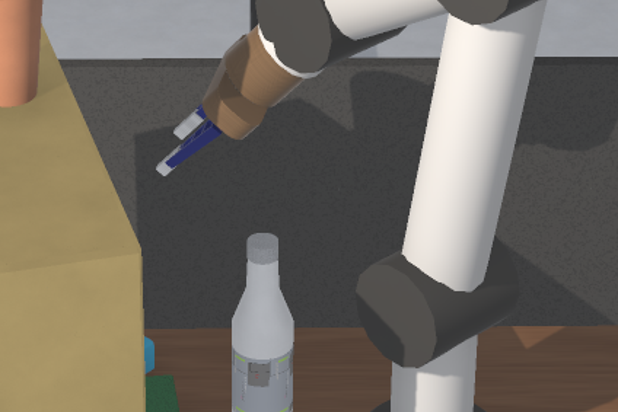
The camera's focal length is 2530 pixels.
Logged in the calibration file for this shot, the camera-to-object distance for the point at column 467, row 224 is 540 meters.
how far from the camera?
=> 540 meters can't be right. It looks like about 2.28 meters.
